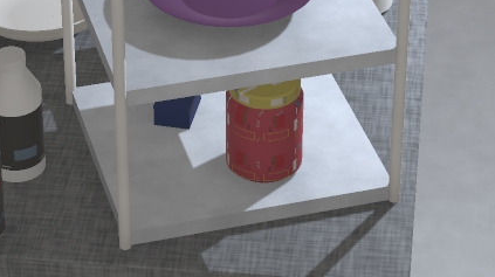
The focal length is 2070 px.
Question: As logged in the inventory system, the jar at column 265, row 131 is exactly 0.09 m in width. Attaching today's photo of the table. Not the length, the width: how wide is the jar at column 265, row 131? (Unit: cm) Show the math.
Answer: Physical size ~ 9.0 cm (your figure)
No estimate is needed, so the answer is 9.0 cm.
